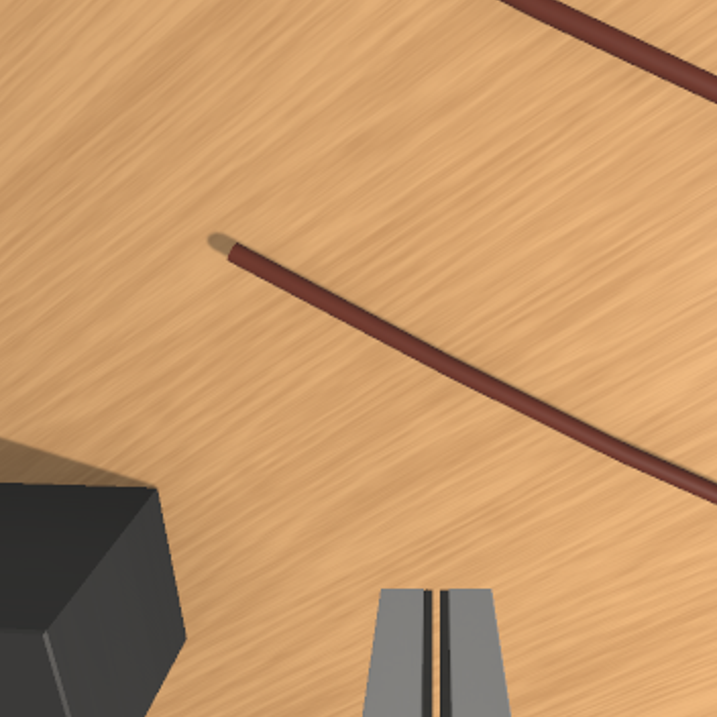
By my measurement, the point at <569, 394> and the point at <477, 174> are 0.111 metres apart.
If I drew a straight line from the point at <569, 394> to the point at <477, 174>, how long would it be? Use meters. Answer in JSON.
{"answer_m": 0.111}

